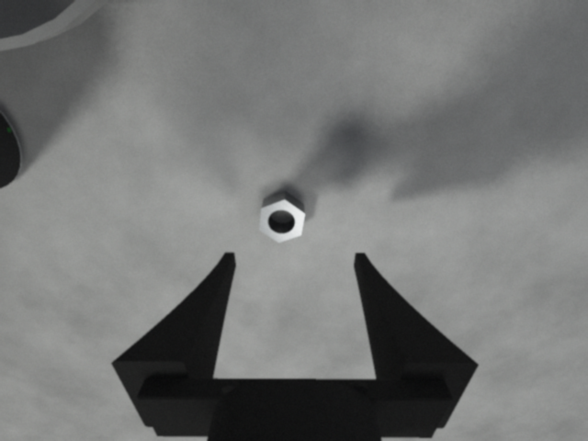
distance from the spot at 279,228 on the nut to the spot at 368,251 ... 65 mm
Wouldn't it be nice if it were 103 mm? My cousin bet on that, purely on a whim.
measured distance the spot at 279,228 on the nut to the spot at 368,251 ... 65 mm
